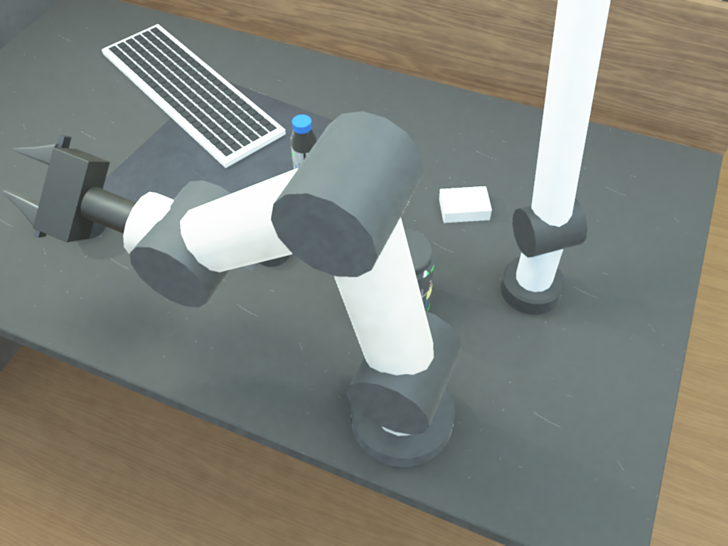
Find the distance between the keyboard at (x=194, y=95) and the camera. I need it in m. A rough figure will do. The z-distance from the camera to the keyboard at (x=194, y=95) is 1.35 m.
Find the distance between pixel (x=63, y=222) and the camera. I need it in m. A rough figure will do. Pixel (x=63, y=222) is at a depth of 0.87 m.
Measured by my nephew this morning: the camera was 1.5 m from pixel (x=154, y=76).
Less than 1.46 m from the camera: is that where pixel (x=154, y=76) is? no
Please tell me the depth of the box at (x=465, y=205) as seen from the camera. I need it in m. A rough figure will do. Relative to the camera, the box at (x=465, y=205) sits at a depth of 1.26 m.
